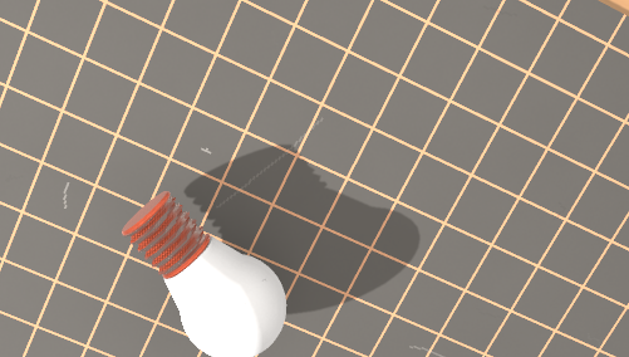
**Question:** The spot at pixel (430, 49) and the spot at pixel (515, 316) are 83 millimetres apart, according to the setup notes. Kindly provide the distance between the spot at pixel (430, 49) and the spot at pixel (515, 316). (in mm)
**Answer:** It comes to 83 millimetres.

